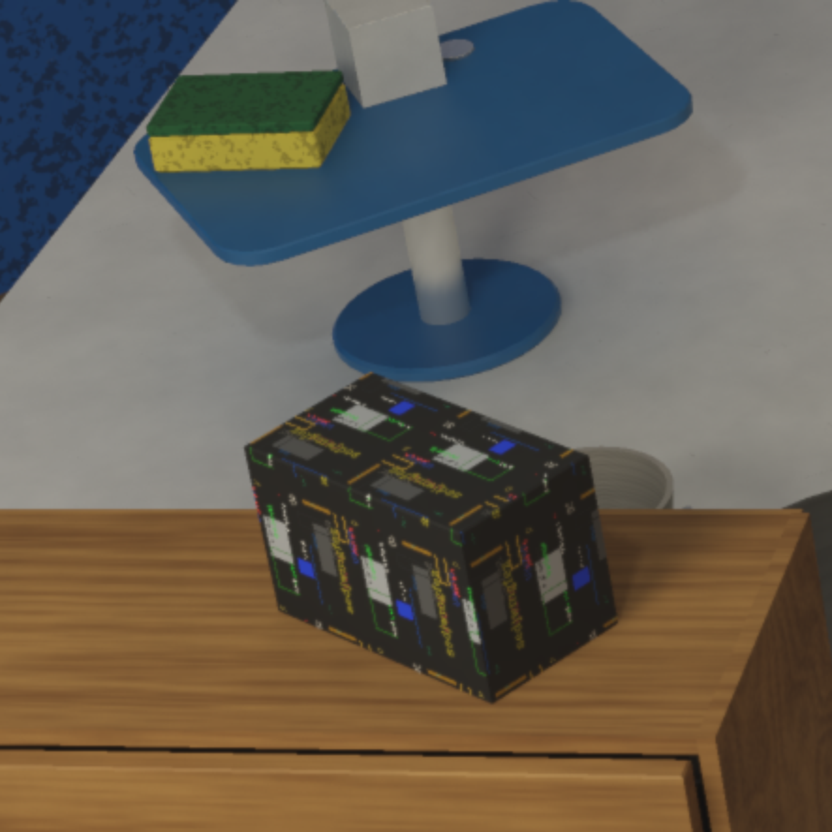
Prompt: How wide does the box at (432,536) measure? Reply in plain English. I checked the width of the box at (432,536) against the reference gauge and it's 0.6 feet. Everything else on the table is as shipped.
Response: For the box at (432,536), the width is 0.6 feet.

